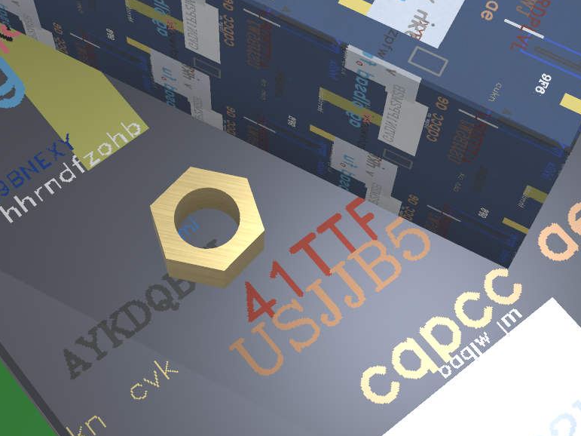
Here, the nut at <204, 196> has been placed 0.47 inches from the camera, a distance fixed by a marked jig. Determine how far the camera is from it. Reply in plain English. Roughly 13.1 inches. The 0.47 inches figure must have the wrong number or unit.
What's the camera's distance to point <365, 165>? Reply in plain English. It's about 12.7 inches away.
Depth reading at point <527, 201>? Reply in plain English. I'd say 11.7 inches.
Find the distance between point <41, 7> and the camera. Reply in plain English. Depth: 13.2 inches.
